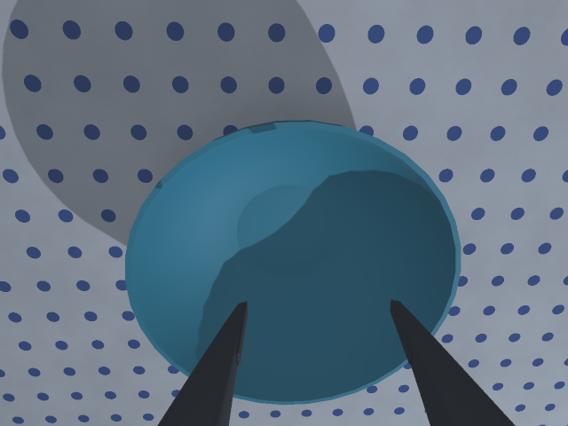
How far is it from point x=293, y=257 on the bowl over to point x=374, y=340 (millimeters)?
approx. 81 mm
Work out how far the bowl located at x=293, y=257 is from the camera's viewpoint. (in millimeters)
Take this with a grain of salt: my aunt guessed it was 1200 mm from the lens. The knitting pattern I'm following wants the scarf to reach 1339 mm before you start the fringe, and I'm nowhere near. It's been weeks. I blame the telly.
approx. 286 mm
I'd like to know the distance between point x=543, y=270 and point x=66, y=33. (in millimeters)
approx. 374 mm
